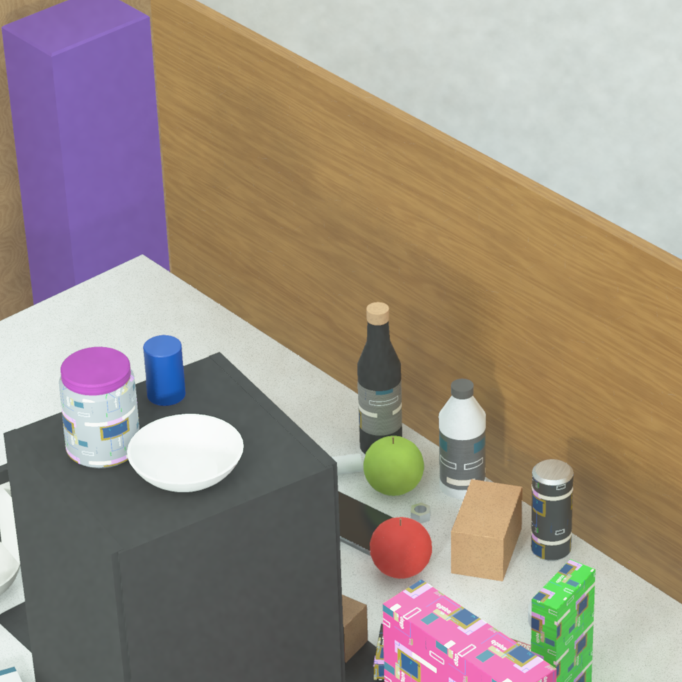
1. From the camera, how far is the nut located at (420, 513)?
3.46 m
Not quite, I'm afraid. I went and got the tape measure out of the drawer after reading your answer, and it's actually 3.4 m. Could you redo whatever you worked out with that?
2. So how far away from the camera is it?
3.4 m
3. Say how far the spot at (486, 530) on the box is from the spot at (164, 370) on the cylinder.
0.55 m
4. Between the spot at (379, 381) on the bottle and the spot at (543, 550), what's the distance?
0.33 m
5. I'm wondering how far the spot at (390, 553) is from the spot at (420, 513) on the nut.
0.16 m
